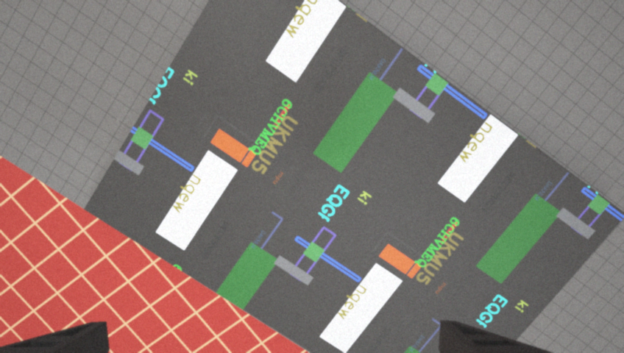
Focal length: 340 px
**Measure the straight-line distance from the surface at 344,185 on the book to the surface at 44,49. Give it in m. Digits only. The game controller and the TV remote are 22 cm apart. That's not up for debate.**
0.163

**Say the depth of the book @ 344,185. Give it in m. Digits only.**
0.164

